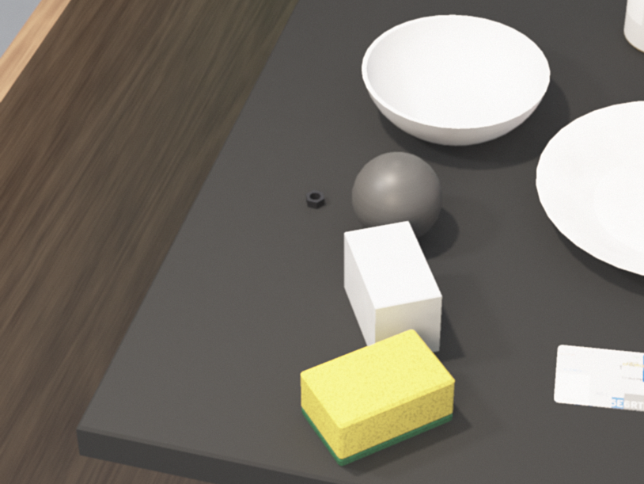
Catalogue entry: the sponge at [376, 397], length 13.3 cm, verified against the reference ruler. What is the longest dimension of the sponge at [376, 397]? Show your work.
True span = 13.3 cm, as given
Answer: 13.3 cm
